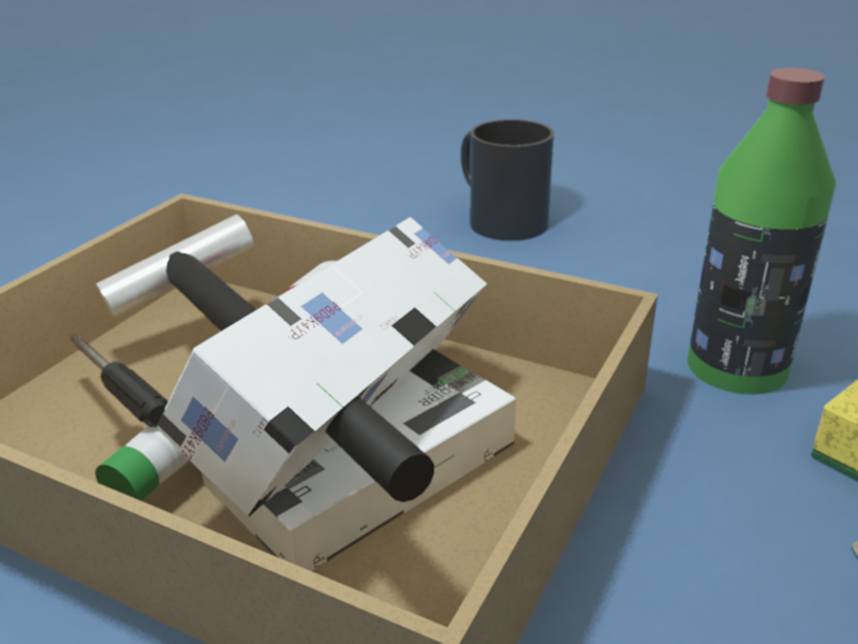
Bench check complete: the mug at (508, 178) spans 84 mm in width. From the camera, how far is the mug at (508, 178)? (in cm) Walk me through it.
True span = 8.4 cm (as stated)
Opposite edges: (464, 177), (551, 182)
Span in the image = sqrt((551 - 464)^2 + (182 - 177)^2) = 87 px
Focal length: about 840 px
Depth = focal length * true span / span in the image = 840 * 8.4 / 87 = 81.1 cm
